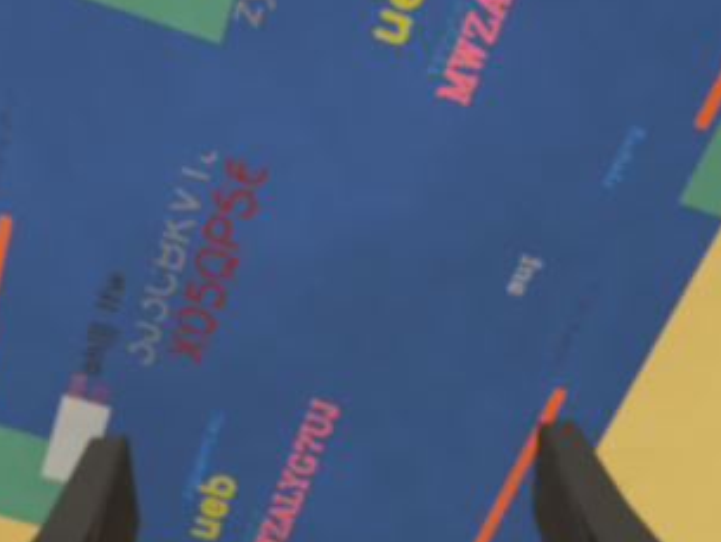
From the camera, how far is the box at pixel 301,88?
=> 211 mm
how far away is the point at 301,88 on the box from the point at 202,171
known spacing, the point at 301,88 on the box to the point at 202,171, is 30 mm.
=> 30 mm
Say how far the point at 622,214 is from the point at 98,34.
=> 126 mm
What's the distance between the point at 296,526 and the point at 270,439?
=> 29 mm
